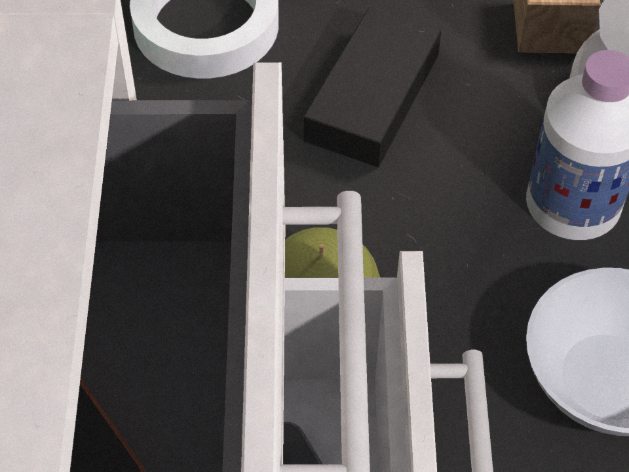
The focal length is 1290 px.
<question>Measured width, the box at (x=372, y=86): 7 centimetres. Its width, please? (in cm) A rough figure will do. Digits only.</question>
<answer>7</answer>
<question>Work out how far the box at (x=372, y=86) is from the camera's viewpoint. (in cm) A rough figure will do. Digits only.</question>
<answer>102</answer>
